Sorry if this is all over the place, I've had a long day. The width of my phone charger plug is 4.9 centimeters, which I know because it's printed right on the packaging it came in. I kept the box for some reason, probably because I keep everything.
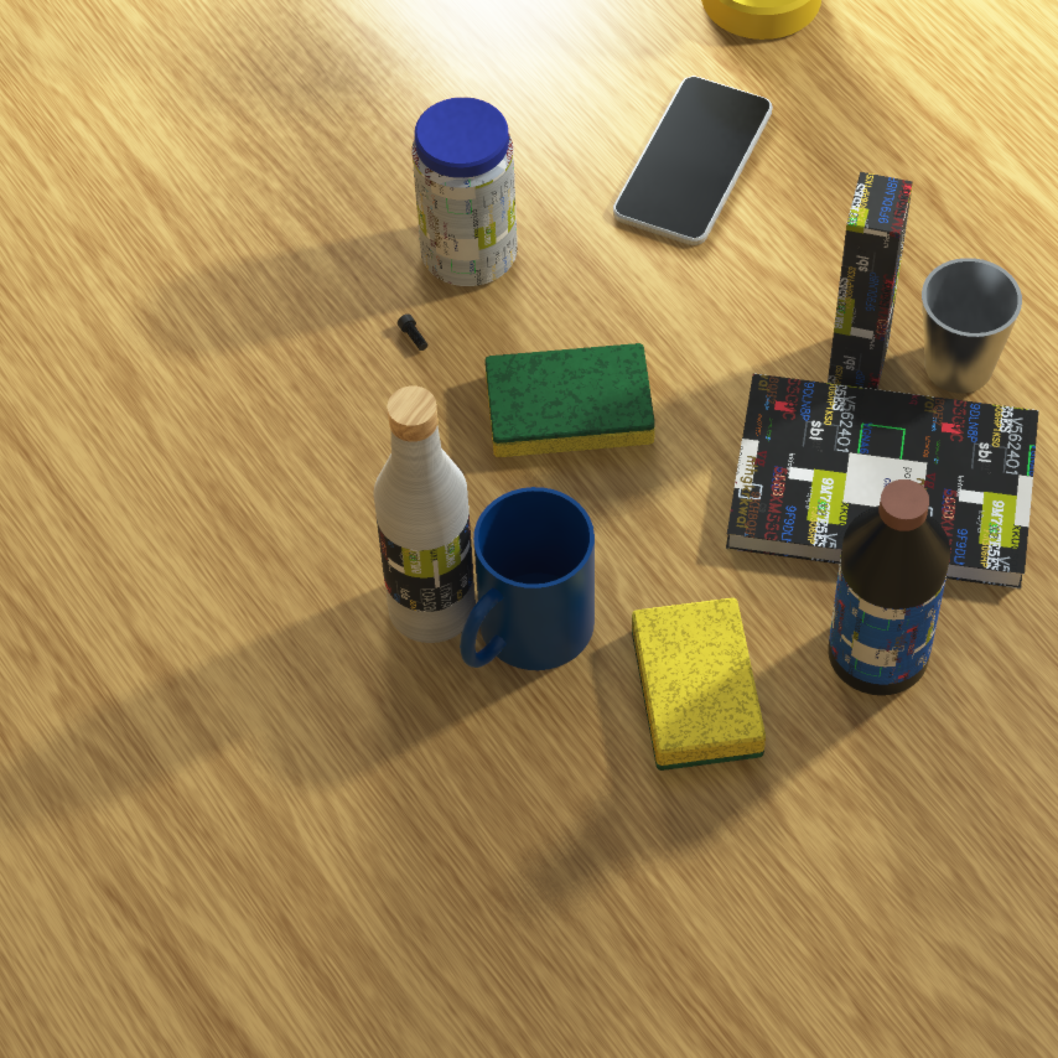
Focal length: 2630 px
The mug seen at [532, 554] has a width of 8 centimeters.
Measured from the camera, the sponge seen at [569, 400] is 186 centimeters away.
